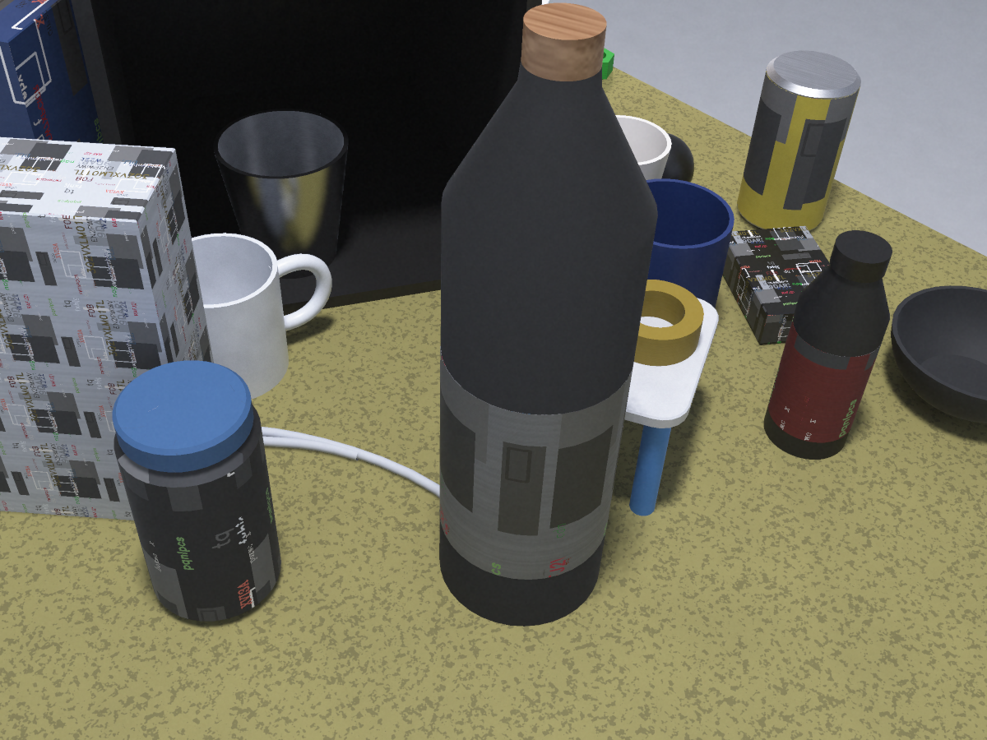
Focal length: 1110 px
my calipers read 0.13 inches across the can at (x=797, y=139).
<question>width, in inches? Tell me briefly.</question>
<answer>That 0.13 inches doesn't fit this picture. I'd estimate 2.5 inches.</answer>
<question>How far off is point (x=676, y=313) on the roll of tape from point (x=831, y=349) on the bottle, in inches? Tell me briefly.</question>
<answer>I'd say 3.4 inches.</answer>
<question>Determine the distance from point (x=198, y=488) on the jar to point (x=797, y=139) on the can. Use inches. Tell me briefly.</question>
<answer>roughly 19.7 inches</answer>
